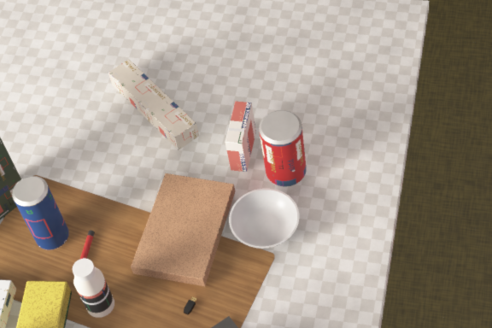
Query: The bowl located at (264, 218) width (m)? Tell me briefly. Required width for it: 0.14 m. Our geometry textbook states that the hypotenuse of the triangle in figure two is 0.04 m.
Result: Maybe 0.11 m.
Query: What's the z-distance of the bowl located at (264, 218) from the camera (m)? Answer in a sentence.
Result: I'd say 1.62 m.
